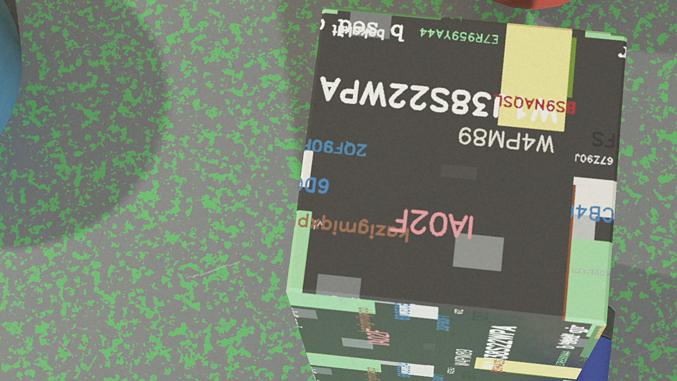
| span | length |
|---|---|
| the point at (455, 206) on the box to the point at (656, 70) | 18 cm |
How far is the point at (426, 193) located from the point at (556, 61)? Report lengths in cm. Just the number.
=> 3.3
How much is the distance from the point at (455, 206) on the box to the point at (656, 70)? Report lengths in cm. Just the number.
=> 18
